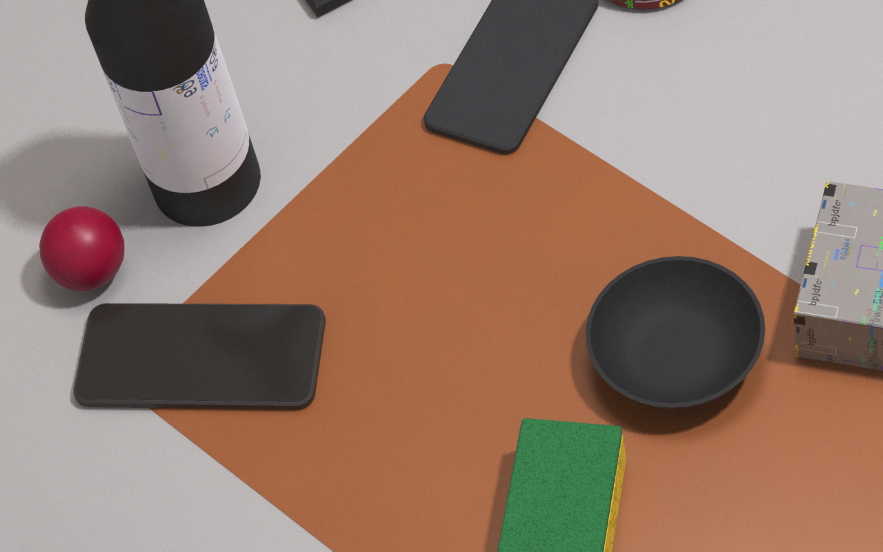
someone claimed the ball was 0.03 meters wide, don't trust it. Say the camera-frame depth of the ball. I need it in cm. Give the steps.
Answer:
Physical size ≈ 5.6 cm
Edge pixels: (39, 248), (124, 248)
Apparent size = 124 − 39 = 85 px
Focal length ≈ 2520 px
Depth = focal length × physical size / apparent size = 2520 × 5.6 / 85 = 166.0 cm
